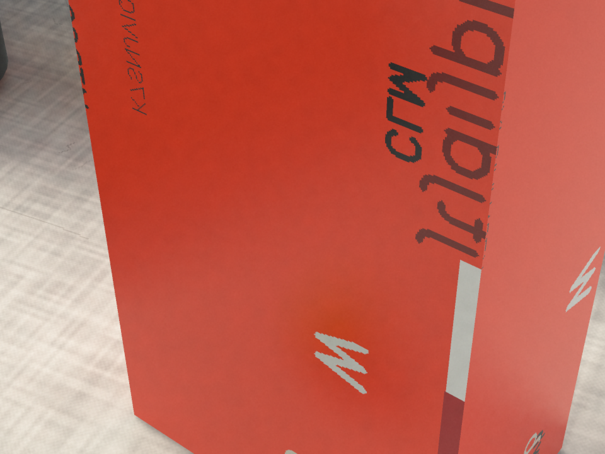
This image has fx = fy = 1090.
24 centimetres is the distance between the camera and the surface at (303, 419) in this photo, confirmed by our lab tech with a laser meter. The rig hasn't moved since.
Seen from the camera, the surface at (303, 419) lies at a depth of 24 centimetres.
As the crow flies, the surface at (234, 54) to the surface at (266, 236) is 4 centimetres.
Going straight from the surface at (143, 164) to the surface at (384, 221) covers 6 centimetres.
